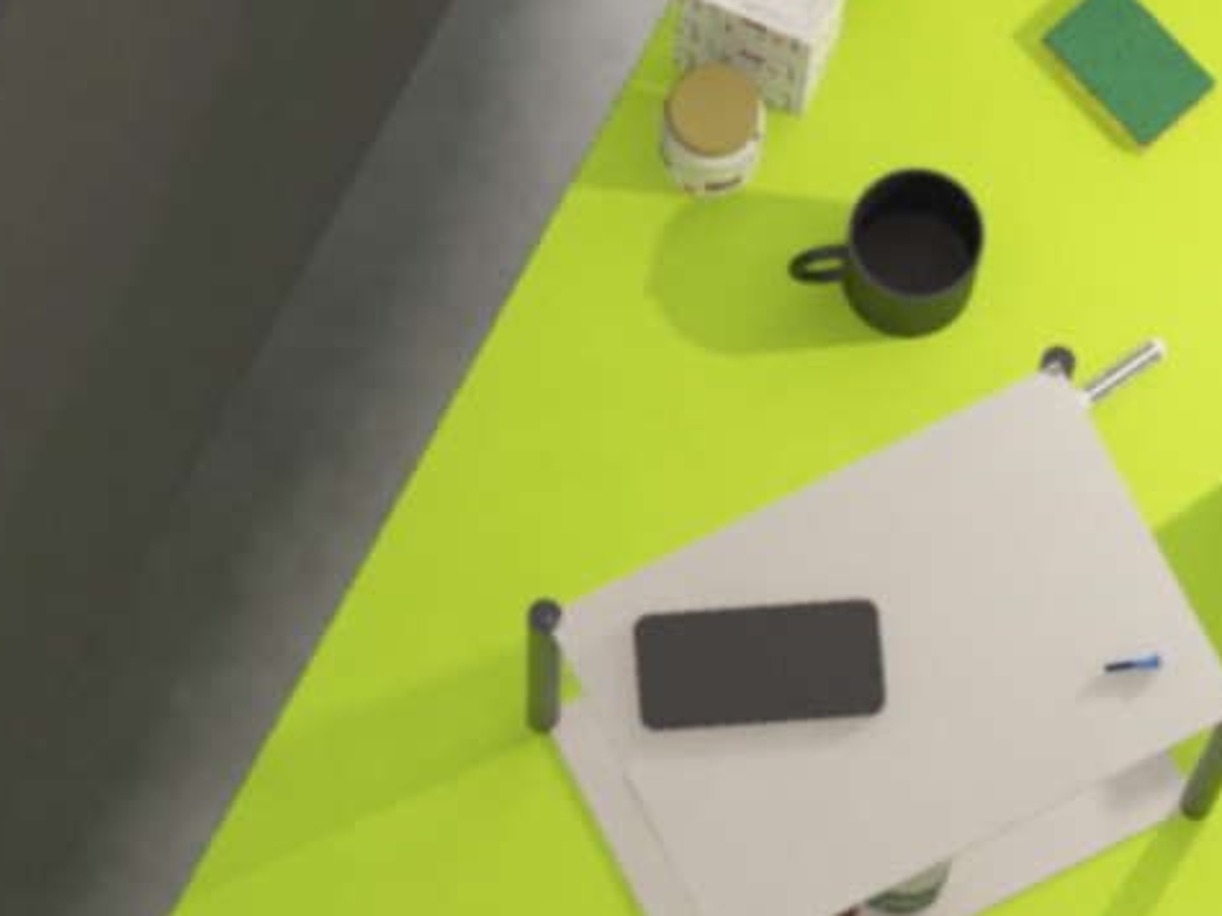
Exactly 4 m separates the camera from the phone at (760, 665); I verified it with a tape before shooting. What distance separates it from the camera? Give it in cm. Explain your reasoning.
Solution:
Depth = 400.0 cm (your figure)
No estimate is needed, so the answer is 400.0 cm.
